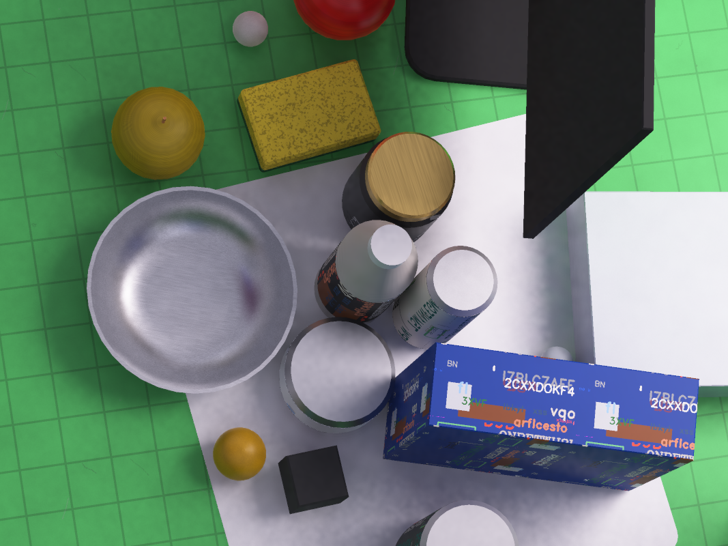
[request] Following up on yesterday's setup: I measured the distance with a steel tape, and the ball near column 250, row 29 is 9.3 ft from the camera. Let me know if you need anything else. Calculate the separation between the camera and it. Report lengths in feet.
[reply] 9.3
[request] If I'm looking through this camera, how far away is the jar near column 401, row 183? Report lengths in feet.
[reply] 8.9
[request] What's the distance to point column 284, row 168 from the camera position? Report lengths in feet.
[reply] 9.3
